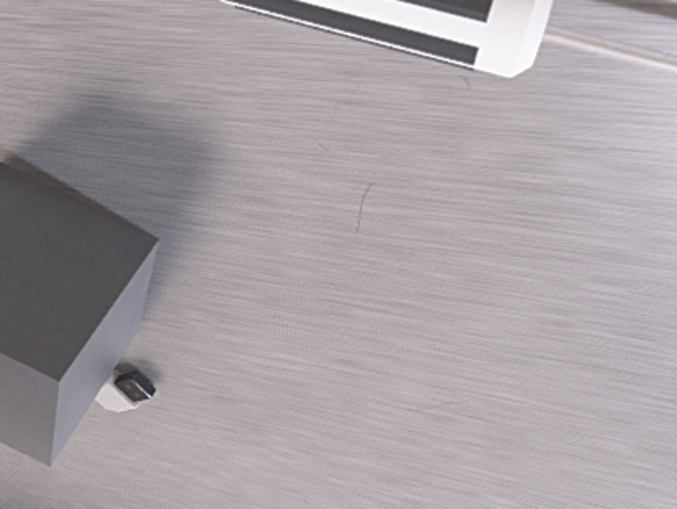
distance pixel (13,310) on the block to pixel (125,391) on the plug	10.1 centimetres
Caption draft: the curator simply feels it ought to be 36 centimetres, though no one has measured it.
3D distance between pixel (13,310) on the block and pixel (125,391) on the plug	10.1 centimetres
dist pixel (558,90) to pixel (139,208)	12.9 centimetres
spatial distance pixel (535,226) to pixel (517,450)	9.8 centimetres
